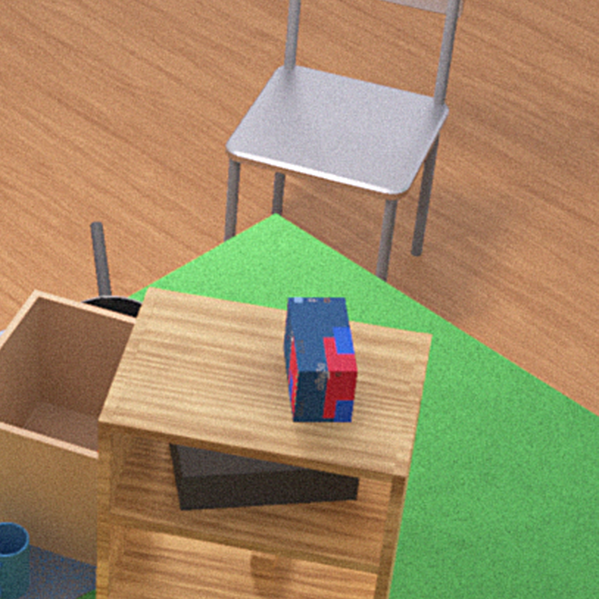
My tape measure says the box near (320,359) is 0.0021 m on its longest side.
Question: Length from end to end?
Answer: It looks closer to 0.15 m, so I'd double-check that 0.0021 m.

